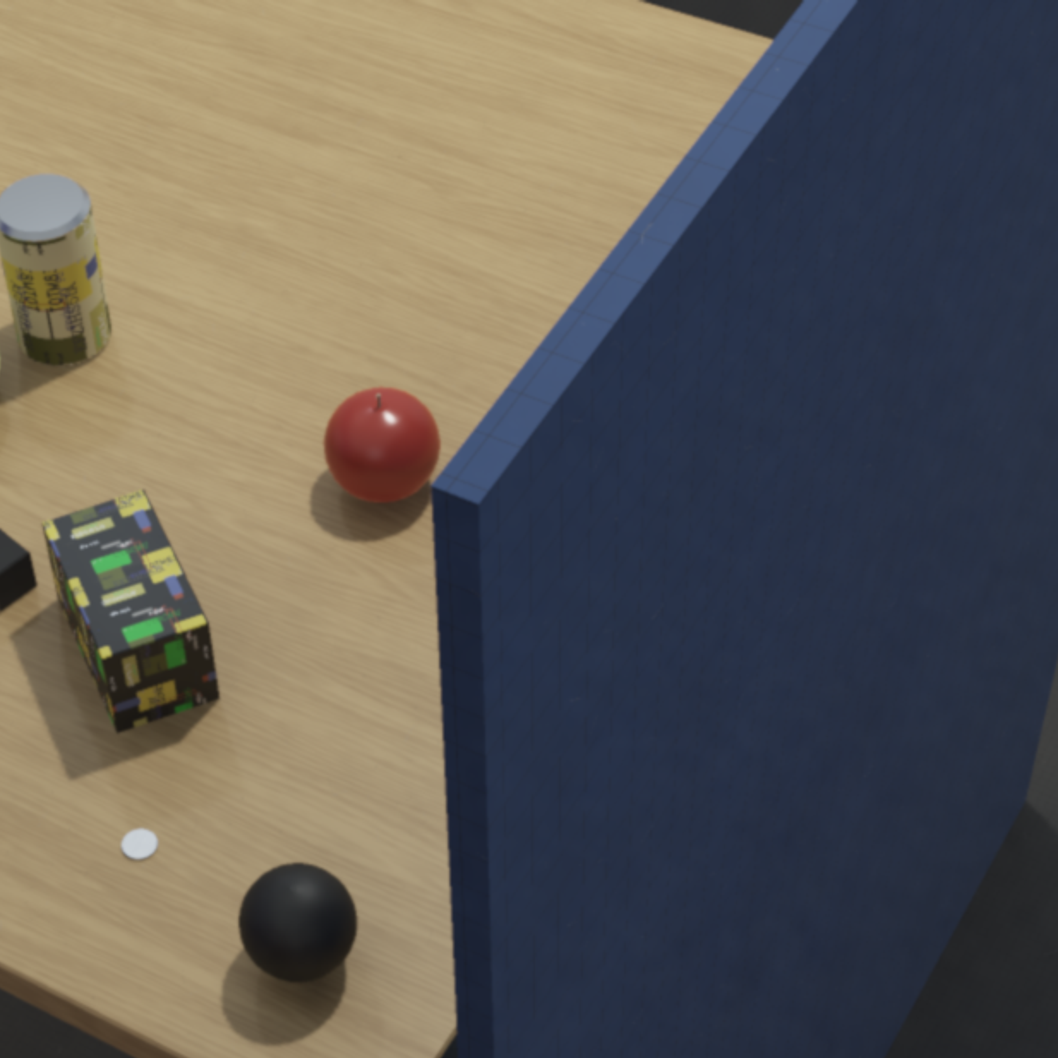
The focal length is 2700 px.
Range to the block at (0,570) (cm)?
170
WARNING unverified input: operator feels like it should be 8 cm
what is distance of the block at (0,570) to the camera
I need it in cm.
170
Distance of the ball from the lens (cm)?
148
